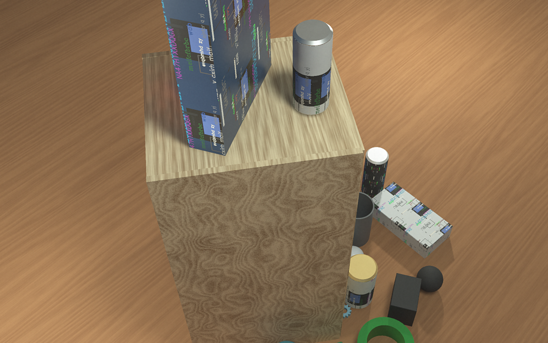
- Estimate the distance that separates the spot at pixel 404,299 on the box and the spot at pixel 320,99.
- 57.9 cm
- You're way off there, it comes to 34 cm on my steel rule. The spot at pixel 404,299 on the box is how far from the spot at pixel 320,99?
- 34 cm
